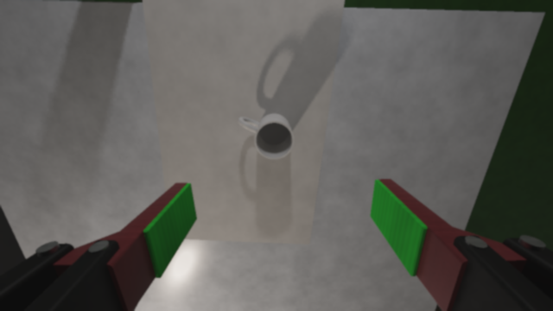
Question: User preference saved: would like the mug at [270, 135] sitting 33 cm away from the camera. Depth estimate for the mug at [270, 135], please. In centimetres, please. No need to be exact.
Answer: around 43 cm

